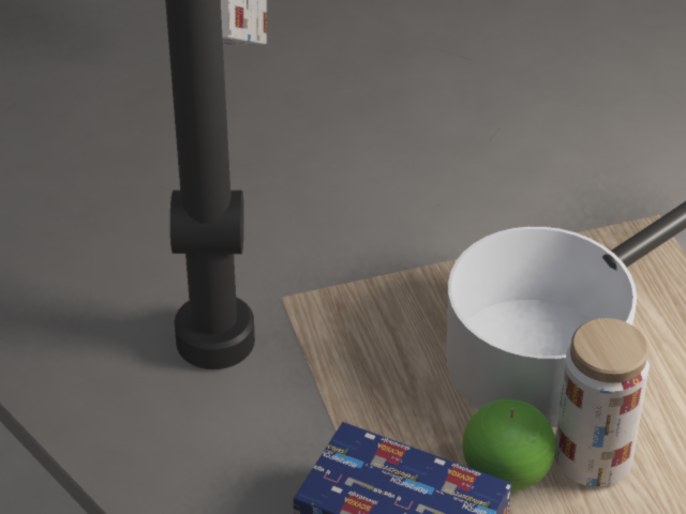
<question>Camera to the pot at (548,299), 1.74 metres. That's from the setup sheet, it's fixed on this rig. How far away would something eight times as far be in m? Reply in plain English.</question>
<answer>That comes to 13.92 metres.</answer>
